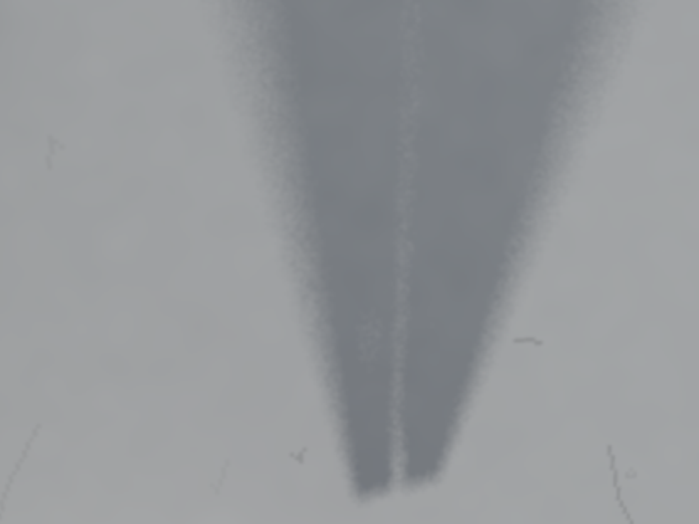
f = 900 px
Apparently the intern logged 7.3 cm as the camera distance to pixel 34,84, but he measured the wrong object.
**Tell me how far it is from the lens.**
9.2 cm

